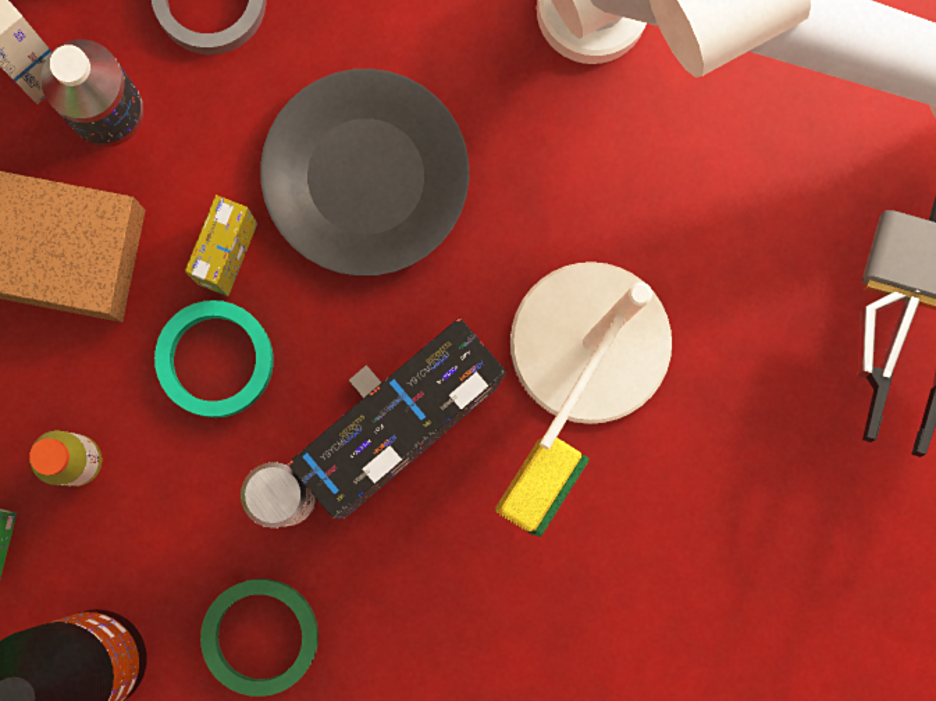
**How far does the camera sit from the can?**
About 133.3 cm

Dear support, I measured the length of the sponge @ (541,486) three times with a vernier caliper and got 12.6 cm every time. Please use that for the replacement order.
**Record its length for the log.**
12.6 cm

